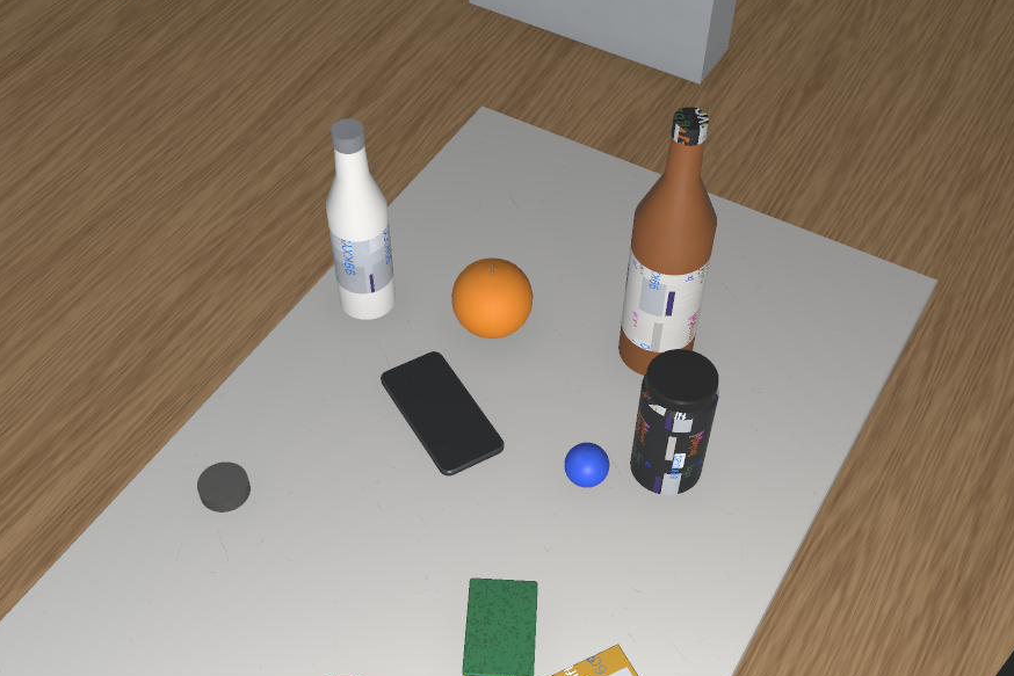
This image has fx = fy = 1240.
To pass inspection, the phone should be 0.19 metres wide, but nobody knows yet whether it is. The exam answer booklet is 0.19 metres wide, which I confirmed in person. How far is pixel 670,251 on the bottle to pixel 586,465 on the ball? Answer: 0.211 metres
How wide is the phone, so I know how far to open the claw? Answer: 0.069 metres
